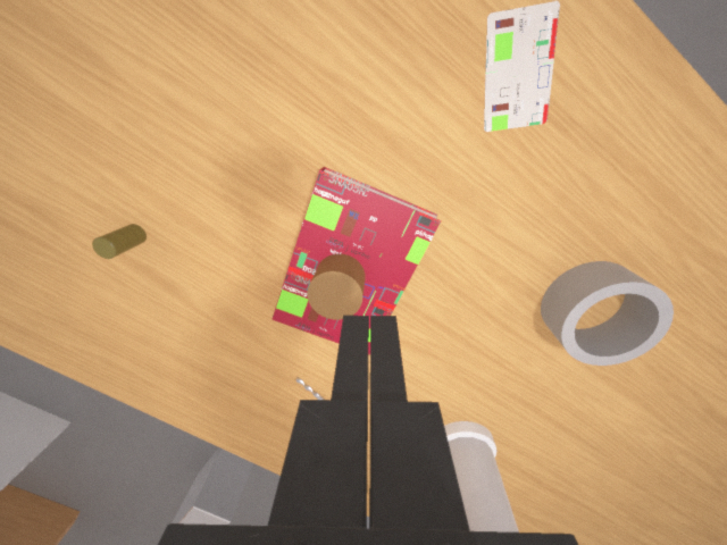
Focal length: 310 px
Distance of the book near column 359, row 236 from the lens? 310 mm
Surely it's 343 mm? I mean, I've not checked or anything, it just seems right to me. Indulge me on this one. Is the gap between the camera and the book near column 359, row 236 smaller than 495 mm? Yes
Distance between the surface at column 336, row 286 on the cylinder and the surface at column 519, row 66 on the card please 243 mm
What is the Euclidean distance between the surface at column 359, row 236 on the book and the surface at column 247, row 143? 141 mm
